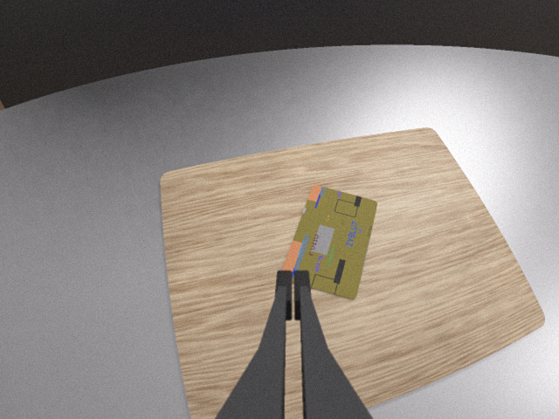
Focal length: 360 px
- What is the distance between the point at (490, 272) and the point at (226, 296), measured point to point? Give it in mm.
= 198
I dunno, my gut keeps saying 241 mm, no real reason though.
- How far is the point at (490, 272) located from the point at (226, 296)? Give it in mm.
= 198
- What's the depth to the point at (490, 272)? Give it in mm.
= 237
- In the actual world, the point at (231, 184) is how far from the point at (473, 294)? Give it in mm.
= 207
